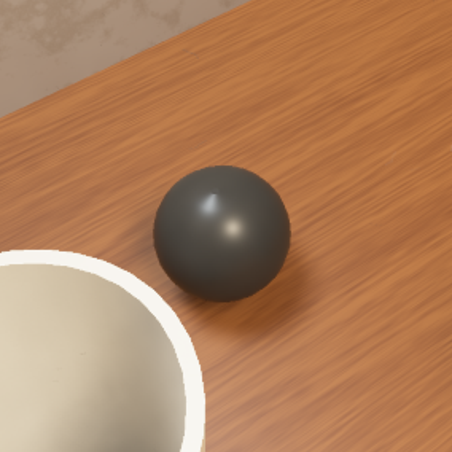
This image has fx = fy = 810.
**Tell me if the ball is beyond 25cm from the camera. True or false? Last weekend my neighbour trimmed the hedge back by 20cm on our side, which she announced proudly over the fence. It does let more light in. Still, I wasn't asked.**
False

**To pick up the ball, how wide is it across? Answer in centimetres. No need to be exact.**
About 4cm

